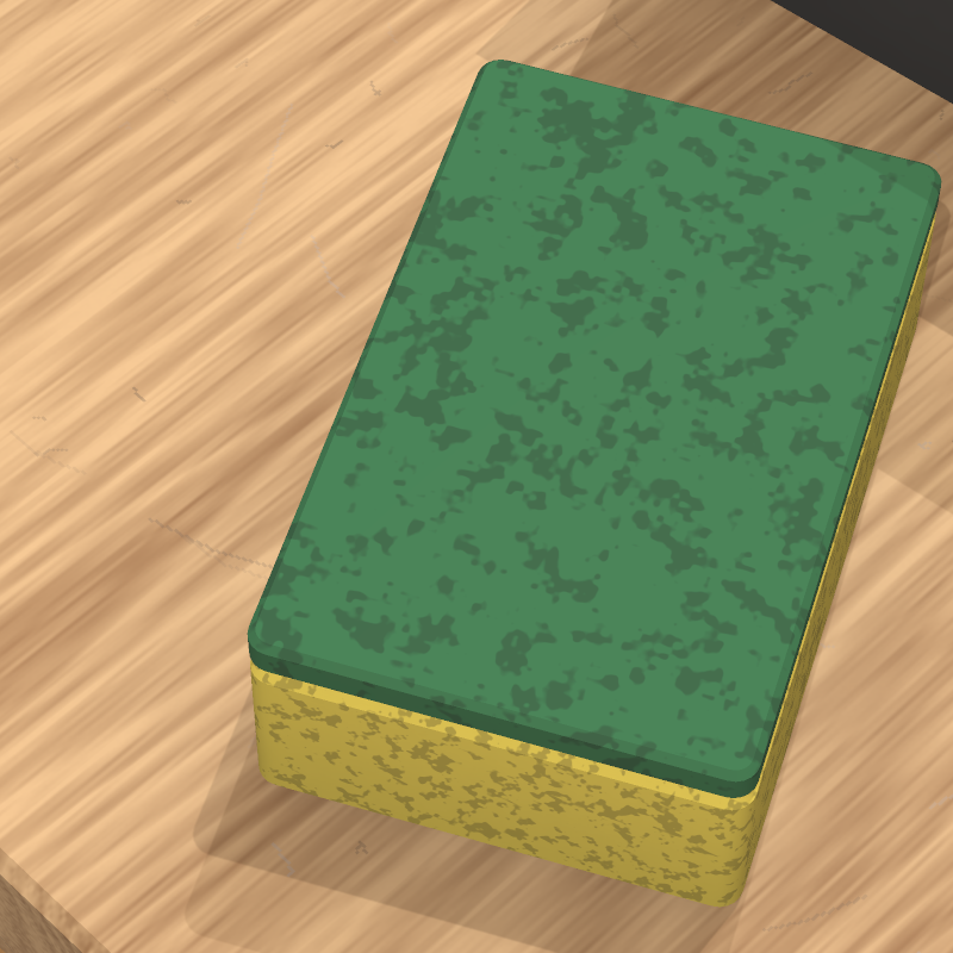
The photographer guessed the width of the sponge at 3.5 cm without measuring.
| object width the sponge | 6.8 cm |
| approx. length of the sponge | 10.4 cm |
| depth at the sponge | 46.4 cm |
